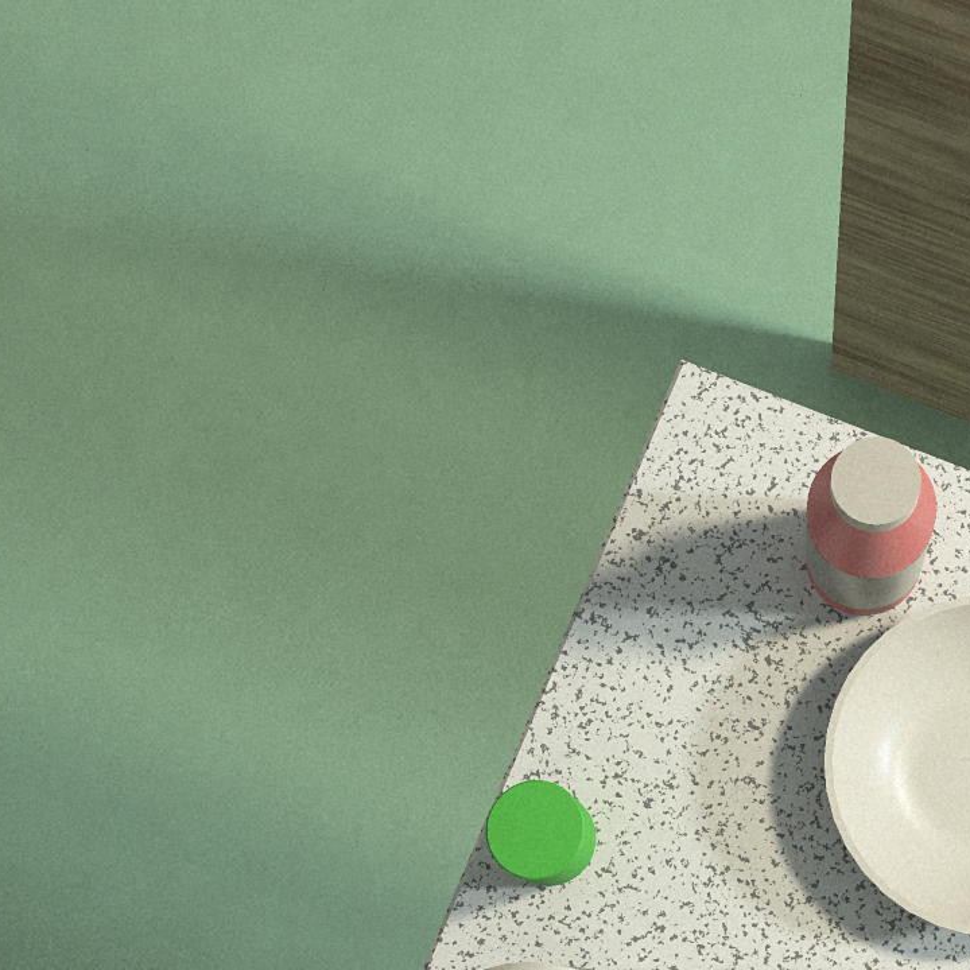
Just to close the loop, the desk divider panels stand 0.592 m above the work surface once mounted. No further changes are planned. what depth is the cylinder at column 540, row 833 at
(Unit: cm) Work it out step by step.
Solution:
True span ≈ 4.1 cm
Edge pixels: (500, 795), (579, 874)
Span in pixels = sqrt((579 - 500)^2 + (874 - 795)^2) = 112 px
Focal length ≈ 2260 px
Distance = focal length * true span / span in pixels = 2260 * 4.1 / 112 = 82.7 cm
